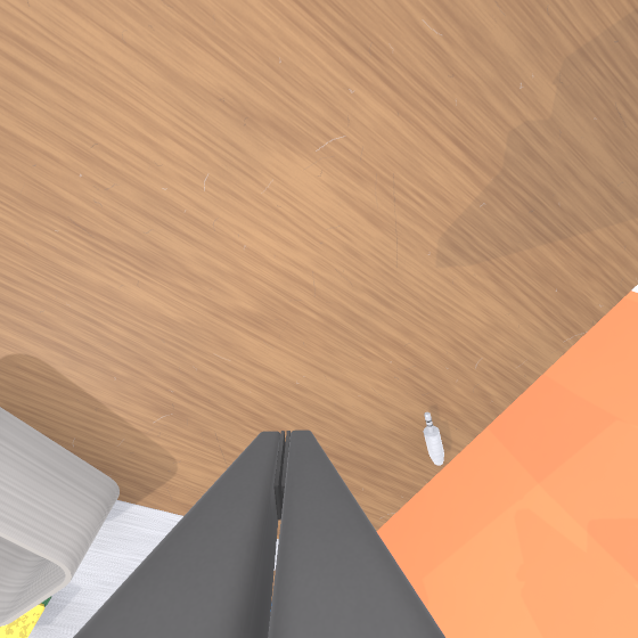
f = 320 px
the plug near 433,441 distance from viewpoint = 7.4 inches
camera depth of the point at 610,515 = 13.8 inches
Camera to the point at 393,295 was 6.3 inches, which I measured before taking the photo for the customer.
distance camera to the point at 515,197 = 5.7 inches
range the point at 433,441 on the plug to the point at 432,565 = 17.7 inches
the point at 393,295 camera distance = 6.3 inches
